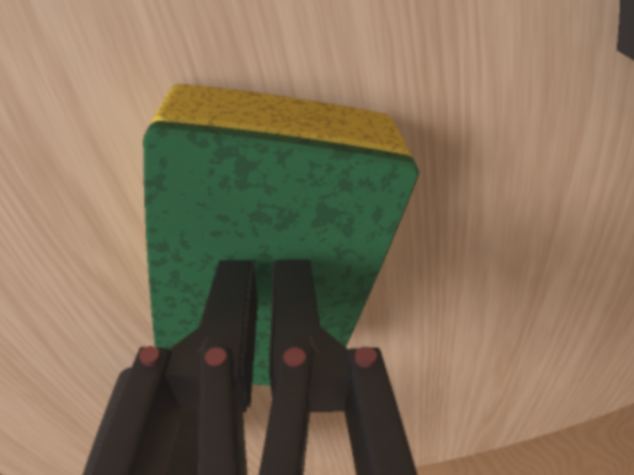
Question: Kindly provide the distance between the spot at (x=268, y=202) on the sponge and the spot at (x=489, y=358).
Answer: 6.8 inches

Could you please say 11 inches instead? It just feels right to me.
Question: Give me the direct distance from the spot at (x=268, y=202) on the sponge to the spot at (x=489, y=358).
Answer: 6.8 inches

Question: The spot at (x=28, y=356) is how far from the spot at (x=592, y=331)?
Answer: 12.6 inches

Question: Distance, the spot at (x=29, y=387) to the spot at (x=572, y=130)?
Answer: 12.1 inches

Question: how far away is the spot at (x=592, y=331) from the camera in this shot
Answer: 8.7 inches

